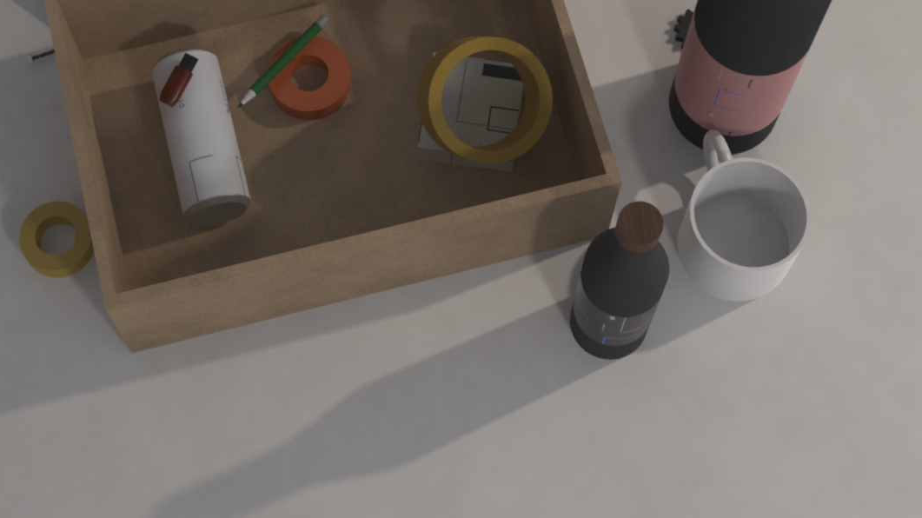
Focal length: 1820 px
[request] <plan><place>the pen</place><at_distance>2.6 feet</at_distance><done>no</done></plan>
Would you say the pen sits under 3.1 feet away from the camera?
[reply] No
